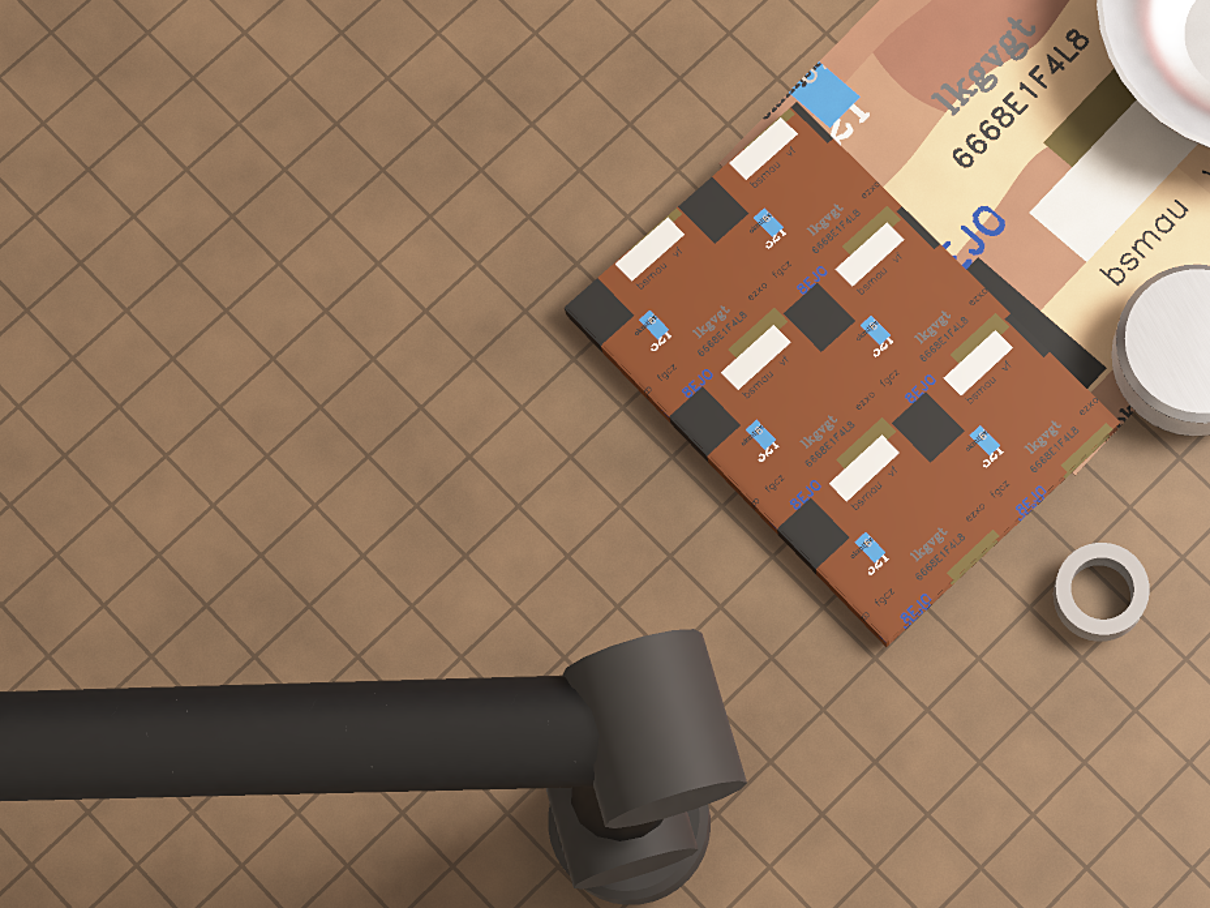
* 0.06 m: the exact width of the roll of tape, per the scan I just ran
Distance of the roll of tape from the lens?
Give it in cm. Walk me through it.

Physical span ≈ 6.0 cm (given)
Edges: (1059, 571), (1143, 613)
Span in pixels = √((1143 - 1059)² + (613 - 571)²) = 94 px
Focal length ≈ 2750 px
Depth = focal length · physical span / span in pixels = 2750 · 6.0 / 94 = 175.5 cm
